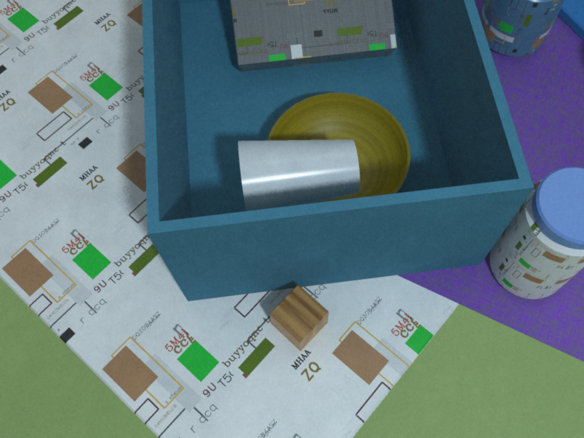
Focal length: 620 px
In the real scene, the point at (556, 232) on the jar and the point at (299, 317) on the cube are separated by 9.3 inches, point to point.
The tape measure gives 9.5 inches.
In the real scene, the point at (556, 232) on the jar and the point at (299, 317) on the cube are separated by 9.5 inches, point to point.
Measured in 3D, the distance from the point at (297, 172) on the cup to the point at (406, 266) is 6 inches.
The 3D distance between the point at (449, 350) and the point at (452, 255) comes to 36.7 inches.
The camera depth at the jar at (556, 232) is 19.9 inches.
